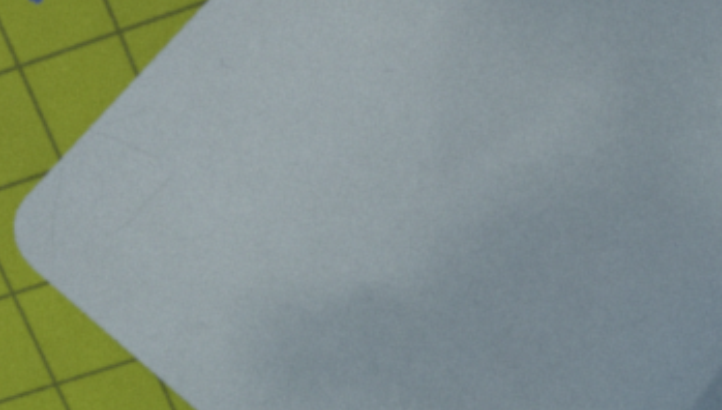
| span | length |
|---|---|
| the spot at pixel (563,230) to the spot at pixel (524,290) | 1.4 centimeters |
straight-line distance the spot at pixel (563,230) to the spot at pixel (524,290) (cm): 1.4
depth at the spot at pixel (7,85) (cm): 20.7
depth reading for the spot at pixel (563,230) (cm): 19.9
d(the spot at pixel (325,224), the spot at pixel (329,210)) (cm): 0.3
